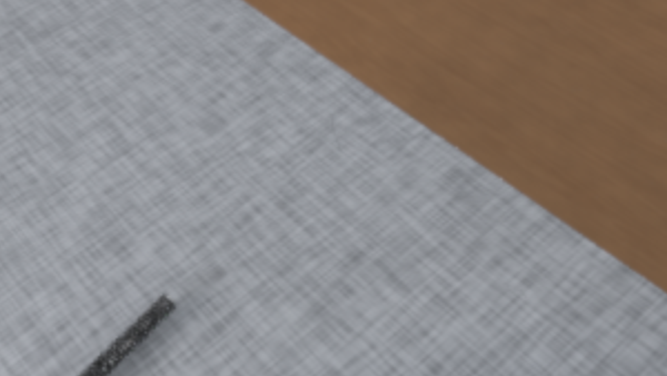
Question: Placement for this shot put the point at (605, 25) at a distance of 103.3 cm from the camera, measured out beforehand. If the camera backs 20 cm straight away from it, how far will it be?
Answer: 123.3 cm

